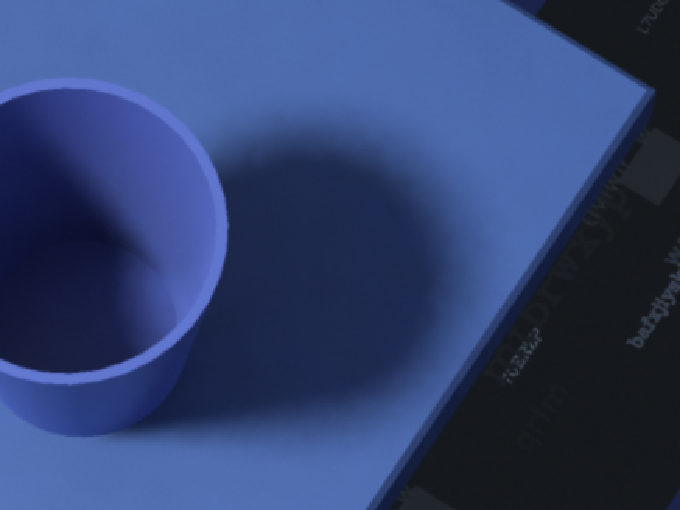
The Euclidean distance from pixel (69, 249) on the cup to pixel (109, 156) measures 0.06 m.
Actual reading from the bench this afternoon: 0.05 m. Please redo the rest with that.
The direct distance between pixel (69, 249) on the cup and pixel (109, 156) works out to 0.05 m.
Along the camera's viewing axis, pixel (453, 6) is 1.32 m out.
